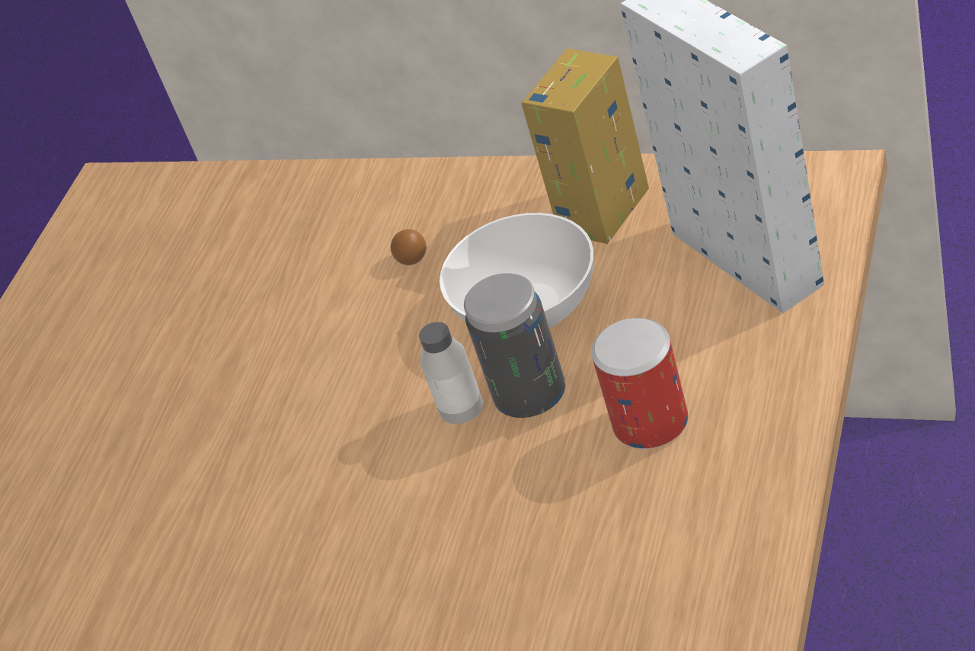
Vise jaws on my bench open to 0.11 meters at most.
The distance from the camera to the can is 1.63 meters.
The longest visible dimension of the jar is 0.15 meters.
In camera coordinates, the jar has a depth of 1.69 meters.
